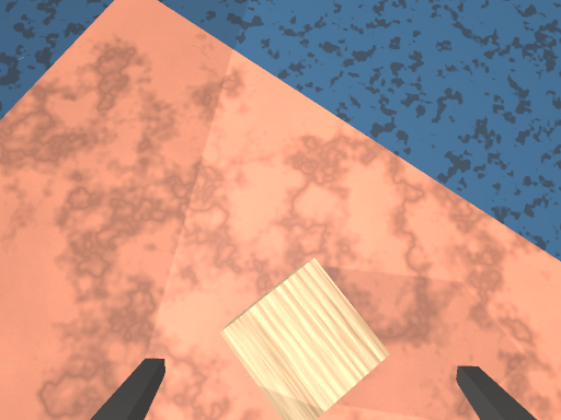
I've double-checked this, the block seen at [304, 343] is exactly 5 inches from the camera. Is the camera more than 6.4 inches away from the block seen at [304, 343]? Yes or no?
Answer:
No.
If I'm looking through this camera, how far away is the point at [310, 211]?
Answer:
Approx. 7.1 inches.
